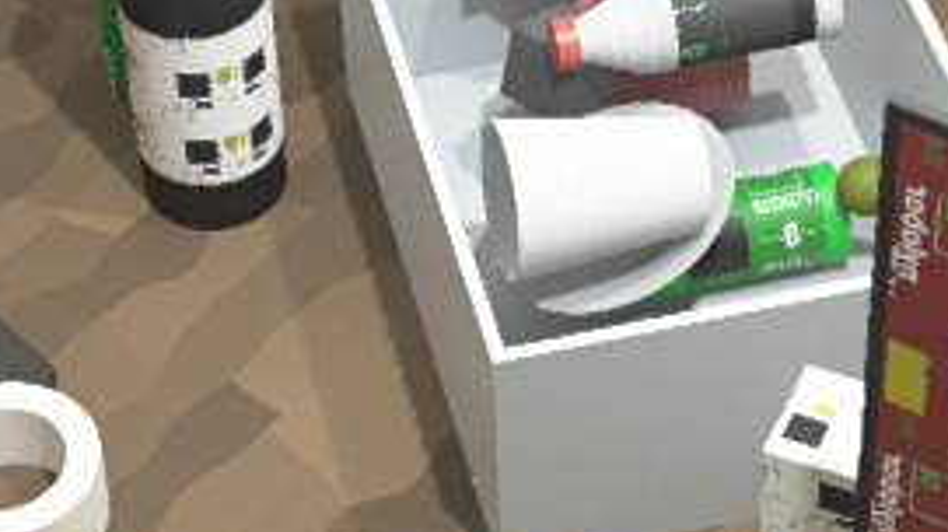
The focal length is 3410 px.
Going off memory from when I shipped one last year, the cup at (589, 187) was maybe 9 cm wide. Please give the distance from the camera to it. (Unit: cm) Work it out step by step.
Actual size ~ 7.5 cm
Edges: (593, 122), (596, 258)
Size in pixels = sqrt((596 - 593)**2 + (258 - 122)**2) = 136 px
Distance = focal length * actual size / size in pixels = 3410 * 7.5 / 136 = 188.1 cm
